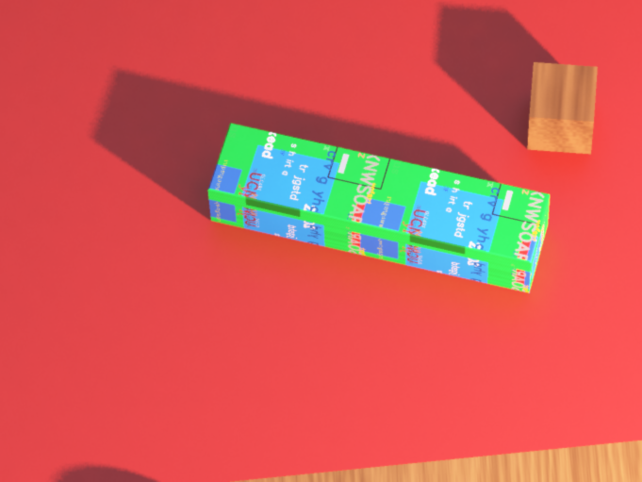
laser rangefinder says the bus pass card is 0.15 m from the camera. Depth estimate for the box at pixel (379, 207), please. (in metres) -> 1.87 m.
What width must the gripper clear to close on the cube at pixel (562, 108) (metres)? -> 0.04 m.
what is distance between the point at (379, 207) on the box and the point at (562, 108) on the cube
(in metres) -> 0.12 m.
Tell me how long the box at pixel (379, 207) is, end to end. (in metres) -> 0.19 m.
